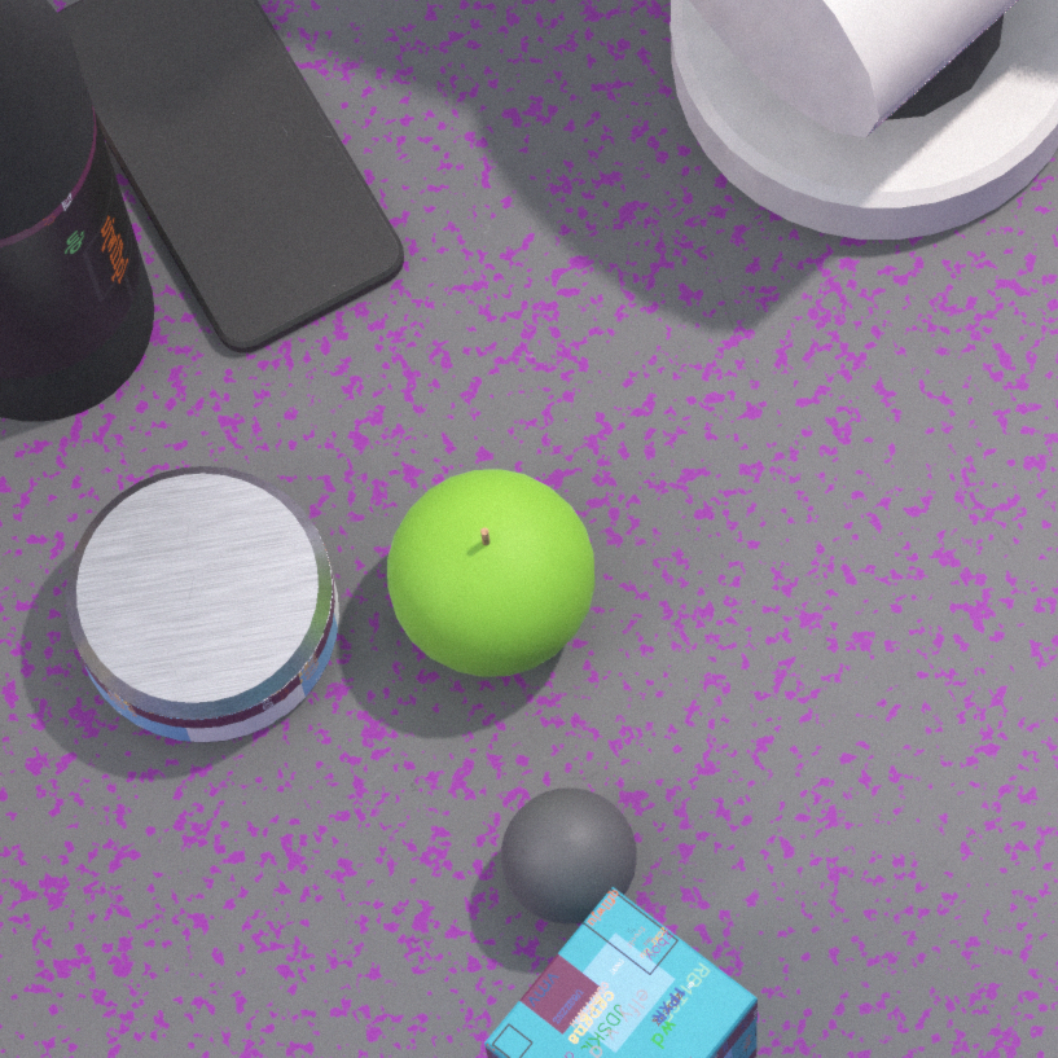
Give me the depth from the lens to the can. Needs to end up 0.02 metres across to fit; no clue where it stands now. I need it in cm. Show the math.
Physical size ≈ 8.4 cm
Edge pixels: (73, 636), (330, 572)
Size in pixels = √((330 - 73)² + (636 - 572)²) = 265 px
Focal length ≈ 4510 px
Depth = focal length × physical size / size in pixels = 4510 × 8.4 / 265 = 143.0 cm
